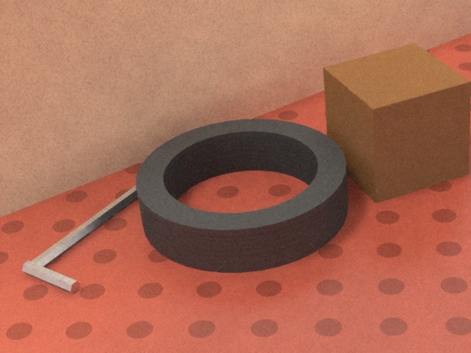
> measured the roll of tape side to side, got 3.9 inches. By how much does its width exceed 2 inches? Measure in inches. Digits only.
1.9
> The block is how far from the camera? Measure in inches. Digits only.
18.7
